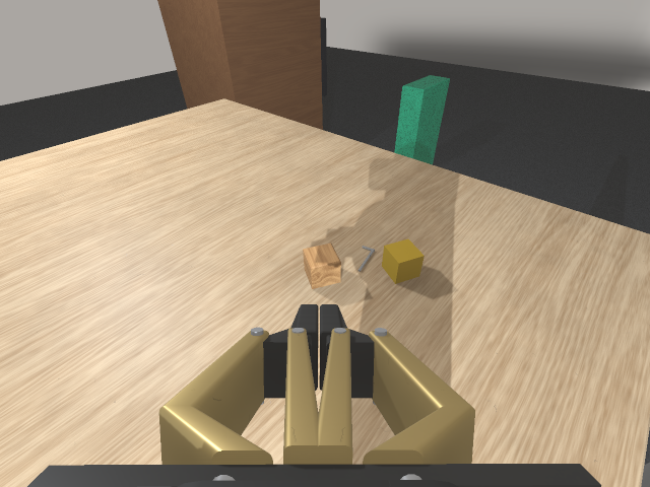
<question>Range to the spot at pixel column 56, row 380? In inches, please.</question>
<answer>12.2 inches</answer>
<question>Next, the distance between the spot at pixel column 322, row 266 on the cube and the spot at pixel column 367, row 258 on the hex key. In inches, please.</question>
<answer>3.2 inches</answer>
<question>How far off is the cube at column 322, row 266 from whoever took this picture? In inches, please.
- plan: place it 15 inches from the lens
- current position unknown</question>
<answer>14.7 inches</answer>
